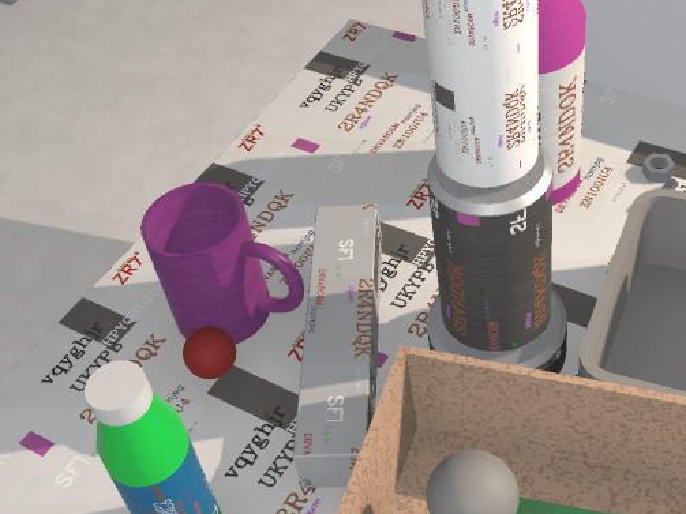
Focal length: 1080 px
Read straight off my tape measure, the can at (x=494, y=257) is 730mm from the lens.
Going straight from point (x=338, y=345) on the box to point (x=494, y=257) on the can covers 168mm.
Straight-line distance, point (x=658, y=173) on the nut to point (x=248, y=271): 382mm.
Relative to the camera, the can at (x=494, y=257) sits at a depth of 730mm.
